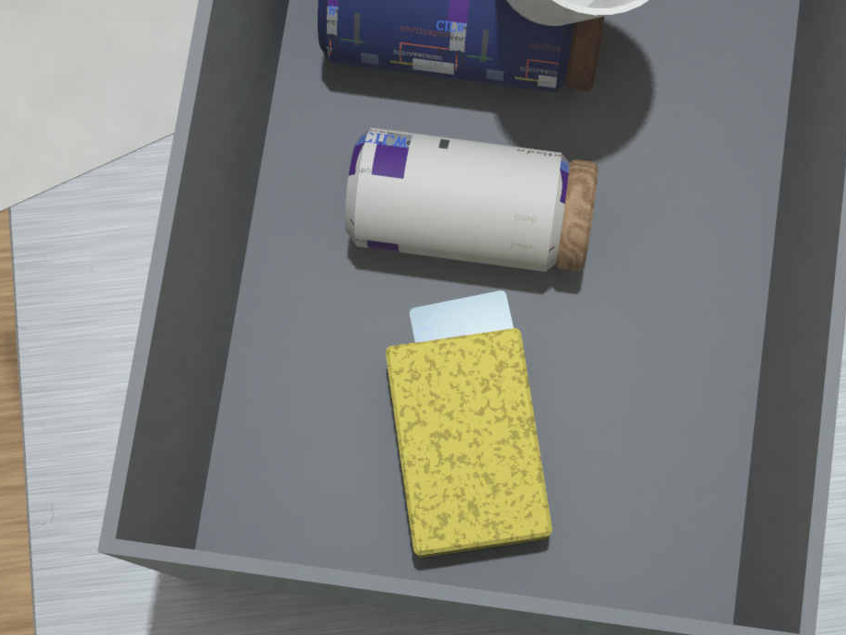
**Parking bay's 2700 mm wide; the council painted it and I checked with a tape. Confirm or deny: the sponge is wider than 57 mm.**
Yes.

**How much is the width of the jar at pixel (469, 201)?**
roughly 61 mm

